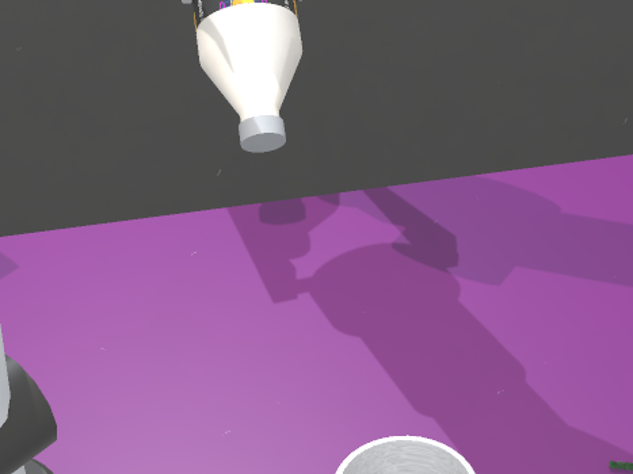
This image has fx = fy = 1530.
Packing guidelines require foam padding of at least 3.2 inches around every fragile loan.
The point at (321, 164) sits 56.1 inches from the camera.
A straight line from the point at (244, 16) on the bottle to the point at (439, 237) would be 7.8 inches long.
